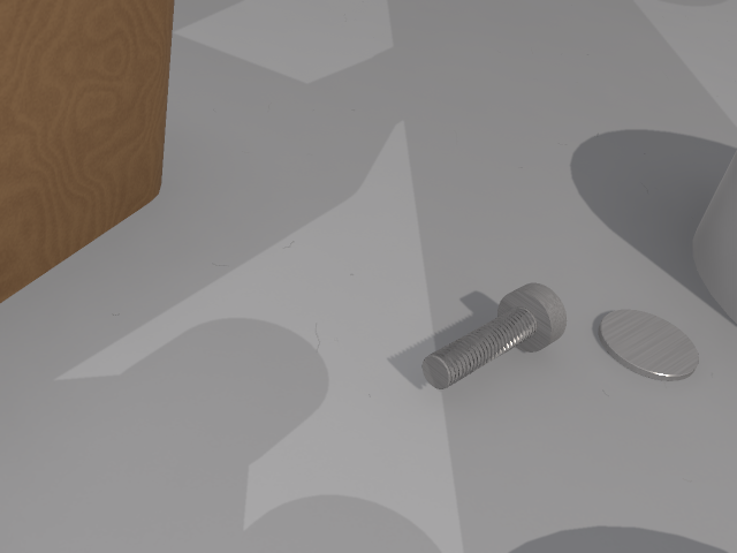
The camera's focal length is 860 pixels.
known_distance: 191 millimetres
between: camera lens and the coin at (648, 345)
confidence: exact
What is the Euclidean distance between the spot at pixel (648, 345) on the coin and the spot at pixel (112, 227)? 121 millimetres
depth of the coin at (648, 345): 191 millimetres
